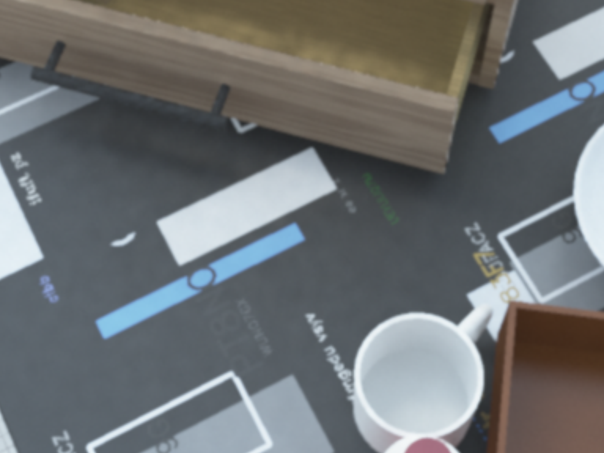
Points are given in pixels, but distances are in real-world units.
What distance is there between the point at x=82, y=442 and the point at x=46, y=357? 2.8 in.
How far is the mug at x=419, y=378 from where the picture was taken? 35.3 in.
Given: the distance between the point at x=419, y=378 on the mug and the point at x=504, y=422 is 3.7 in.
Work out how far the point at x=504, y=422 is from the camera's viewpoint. 30 in.
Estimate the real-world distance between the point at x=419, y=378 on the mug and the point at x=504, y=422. 3.7 in.
